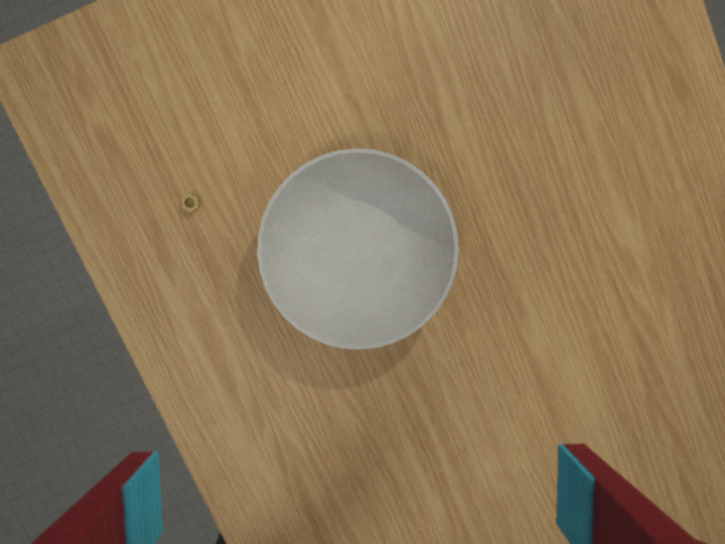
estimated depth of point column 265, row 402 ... 41.9 centimetres
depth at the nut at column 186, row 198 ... 39.2 centimetres
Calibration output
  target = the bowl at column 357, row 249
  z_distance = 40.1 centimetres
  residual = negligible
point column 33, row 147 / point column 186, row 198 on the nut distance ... 12.8 centimetres
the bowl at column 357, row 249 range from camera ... 40.1 centimetres
